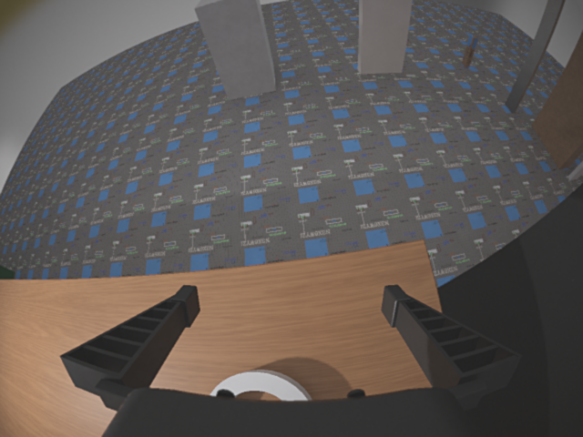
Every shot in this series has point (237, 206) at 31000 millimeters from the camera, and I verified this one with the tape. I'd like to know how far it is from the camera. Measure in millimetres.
It looks closer to 1427 millimeters, so I'd double-check that 31000 millimeters.
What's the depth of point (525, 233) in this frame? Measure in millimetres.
Approx. 376 millimeters
